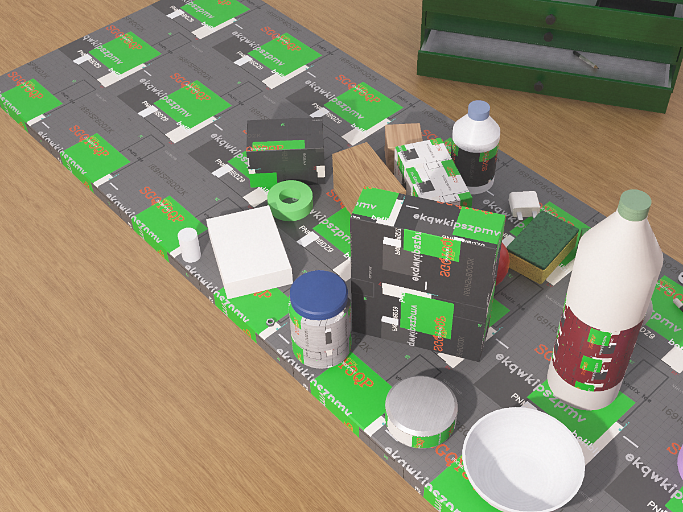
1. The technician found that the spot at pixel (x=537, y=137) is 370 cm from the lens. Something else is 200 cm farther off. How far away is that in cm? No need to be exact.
570 cm
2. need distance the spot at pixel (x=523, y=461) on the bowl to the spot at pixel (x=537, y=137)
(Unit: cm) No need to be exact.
238 cm
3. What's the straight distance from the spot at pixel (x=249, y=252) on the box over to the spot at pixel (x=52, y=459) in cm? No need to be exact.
136 cm
